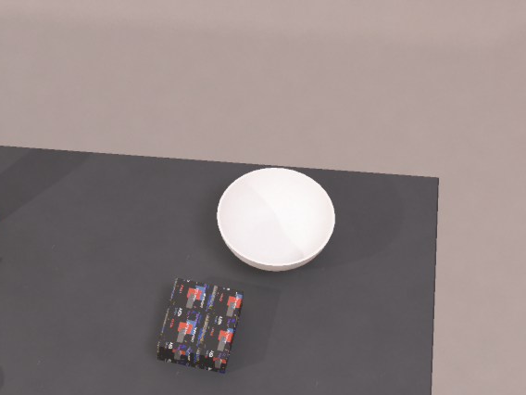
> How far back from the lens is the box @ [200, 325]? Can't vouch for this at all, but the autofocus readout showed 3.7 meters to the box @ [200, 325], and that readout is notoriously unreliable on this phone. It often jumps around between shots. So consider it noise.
3.56 meters
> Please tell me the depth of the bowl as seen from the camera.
3.69 meters
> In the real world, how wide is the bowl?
0.15 meters
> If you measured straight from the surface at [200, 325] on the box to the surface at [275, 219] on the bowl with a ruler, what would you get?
0.22 meters
